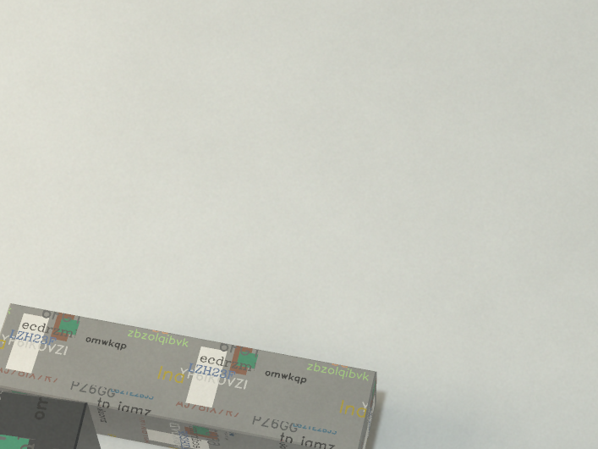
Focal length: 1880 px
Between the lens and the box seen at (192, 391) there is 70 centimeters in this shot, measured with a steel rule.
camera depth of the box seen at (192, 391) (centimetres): 70
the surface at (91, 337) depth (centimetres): 71.3
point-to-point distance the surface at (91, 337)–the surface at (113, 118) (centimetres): 12.1
